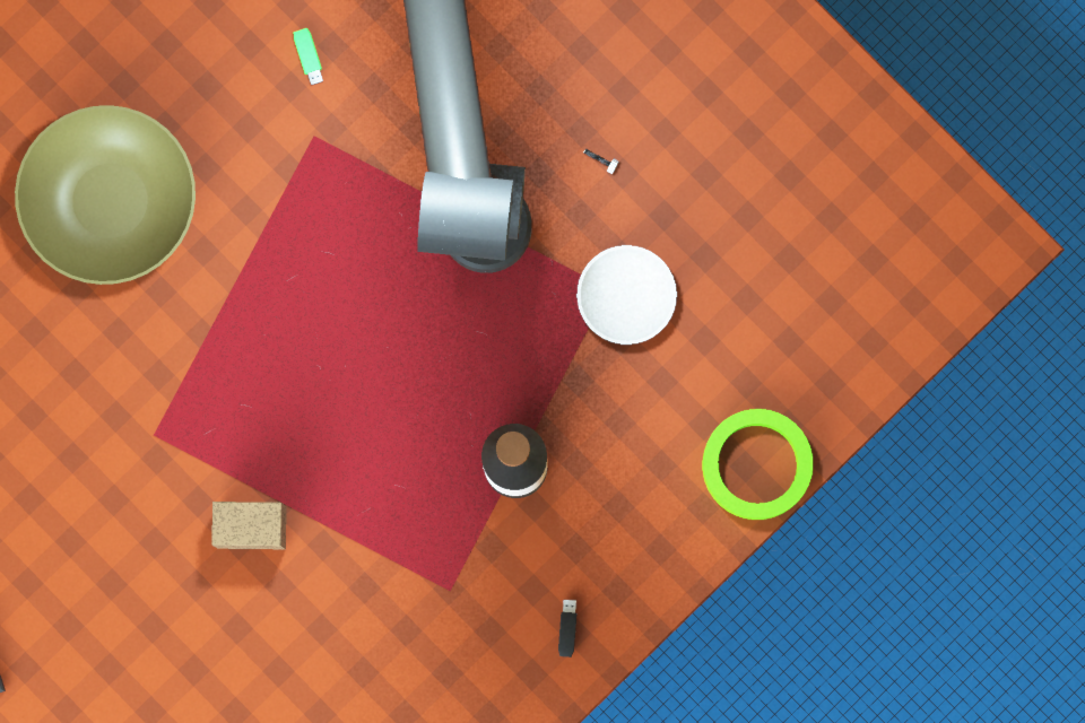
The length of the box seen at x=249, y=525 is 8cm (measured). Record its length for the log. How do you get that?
Physical size = 8.0 cm (from the question)
No estimate is needed, so the answer is 8.0 cm.
